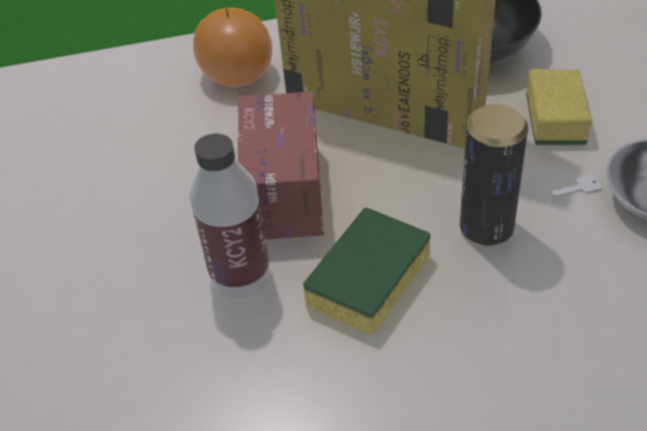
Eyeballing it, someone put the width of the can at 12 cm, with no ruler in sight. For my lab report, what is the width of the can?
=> Approximately 5.2 cm.
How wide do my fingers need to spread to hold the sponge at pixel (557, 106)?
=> Approximately 6.2 cm.
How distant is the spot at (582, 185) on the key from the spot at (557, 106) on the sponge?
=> Approximately 9.1 cm.
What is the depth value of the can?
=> Approximately 79.7 cm.
